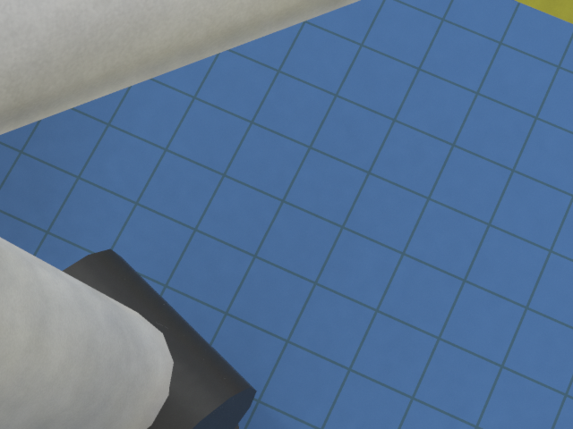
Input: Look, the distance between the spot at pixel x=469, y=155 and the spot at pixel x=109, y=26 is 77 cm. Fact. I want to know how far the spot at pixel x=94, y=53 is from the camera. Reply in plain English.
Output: The depth is 32.7 cm.
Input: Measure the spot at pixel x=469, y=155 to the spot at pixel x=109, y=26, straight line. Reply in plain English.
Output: I get 77 cm.
